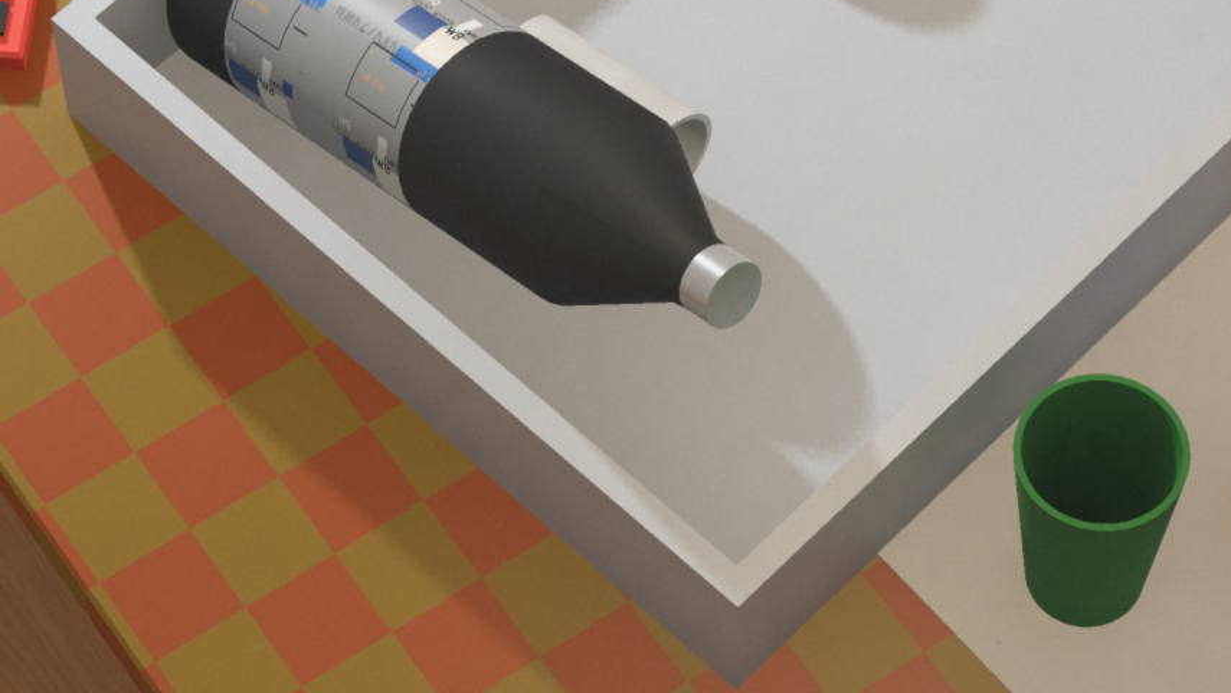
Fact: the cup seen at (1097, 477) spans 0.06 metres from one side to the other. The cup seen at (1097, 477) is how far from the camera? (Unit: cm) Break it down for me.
Physical size: about 6.0 cm (from the question)
Opposite edges: (1018, 499), (1177, 499)
Apparent size = 1177 - 1018 = 159 px
Focal length: about 5380 px
Distance = focal length * physical size / apparent size = 5380 * 6.0 / 159 = 203.0 cm
